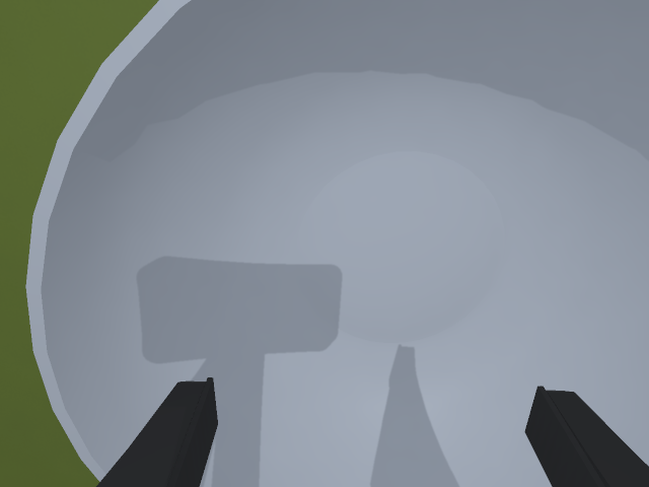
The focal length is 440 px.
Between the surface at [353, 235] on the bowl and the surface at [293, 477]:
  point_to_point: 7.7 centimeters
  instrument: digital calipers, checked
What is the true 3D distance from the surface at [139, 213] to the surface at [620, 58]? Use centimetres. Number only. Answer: 11
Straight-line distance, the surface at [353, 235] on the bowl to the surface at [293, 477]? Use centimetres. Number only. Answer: 7.7
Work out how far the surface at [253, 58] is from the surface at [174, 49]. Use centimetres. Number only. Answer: 2.2
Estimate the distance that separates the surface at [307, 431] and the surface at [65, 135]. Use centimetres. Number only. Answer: 11.4
